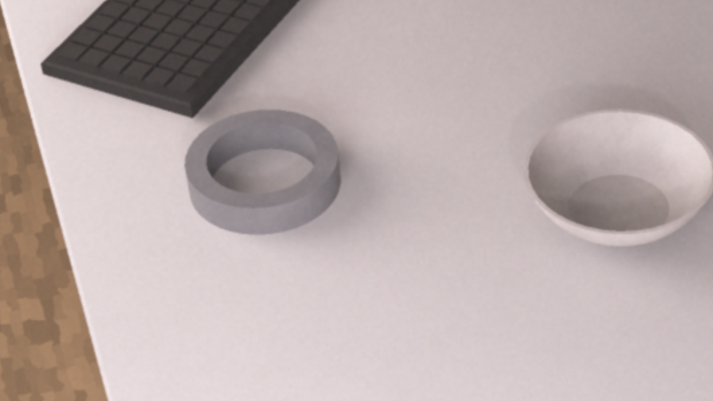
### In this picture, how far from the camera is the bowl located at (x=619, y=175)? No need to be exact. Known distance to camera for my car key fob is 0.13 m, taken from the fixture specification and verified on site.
1.3 m

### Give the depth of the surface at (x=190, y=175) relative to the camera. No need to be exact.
1.3 m

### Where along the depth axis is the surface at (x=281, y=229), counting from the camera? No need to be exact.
1.3 m

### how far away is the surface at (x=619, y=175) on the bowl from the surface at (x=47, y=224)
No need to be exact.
1.4 m

